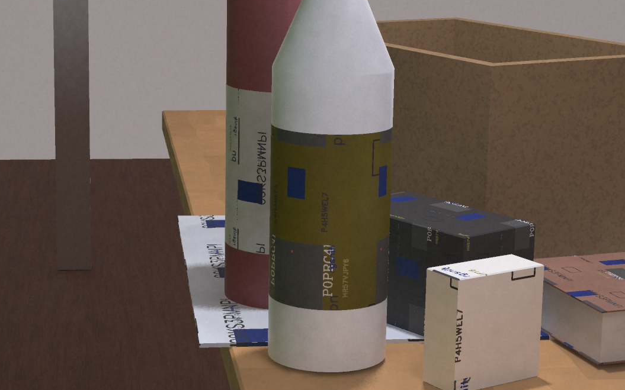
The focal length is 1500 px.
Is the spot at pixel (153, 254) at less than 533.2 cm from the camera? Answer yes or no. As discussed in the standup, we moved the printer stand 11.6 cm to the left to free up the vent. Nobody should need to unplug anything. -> Yes.
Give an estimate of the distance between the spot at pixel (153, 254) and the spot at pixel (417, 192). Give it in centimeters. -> ~316.5 cm.
